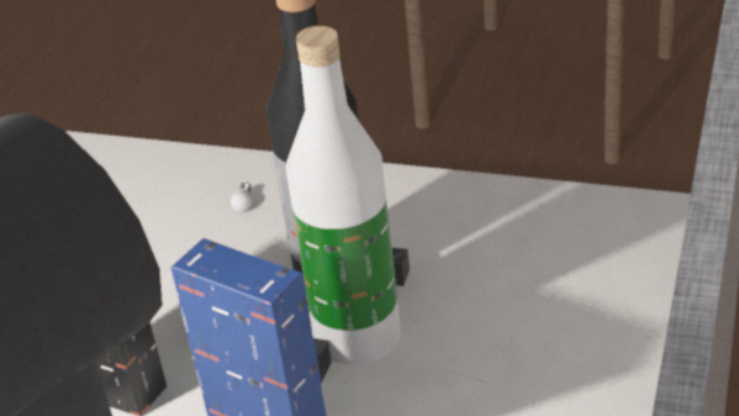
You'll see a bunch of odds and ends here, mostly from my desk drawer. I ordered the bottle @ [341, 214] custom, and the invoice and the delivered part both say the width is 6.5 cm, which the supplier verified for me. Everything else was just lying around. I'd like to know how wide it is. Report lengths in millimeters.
It's 65 mm, as stated.
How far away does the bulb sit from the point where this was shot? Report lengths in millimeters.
It's 1194 mm away.
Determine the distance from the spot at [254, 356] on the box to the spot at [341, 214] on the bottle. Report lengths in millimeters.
122 mm
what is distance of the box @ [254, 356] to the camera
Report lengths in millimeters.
The camera is 906 mm from the box @ [254, 356].
